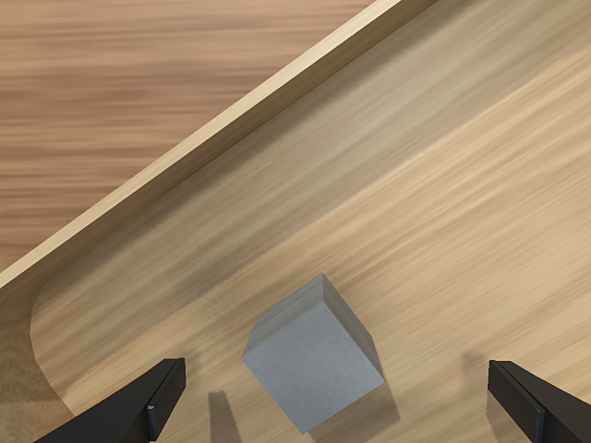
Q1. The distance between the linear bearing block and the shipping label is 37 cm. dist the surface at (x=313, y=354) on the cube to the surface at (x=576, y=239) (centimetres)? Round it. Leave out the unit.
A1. 10

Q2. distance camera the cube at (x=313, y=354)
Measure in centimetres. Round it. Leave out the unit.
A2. 13

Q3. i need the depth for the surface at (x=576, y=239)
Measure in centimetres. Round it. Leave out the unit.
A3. 15

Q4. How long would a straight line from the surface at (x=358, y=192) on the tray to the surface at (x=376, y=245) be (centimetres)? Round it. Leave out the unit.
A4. 2

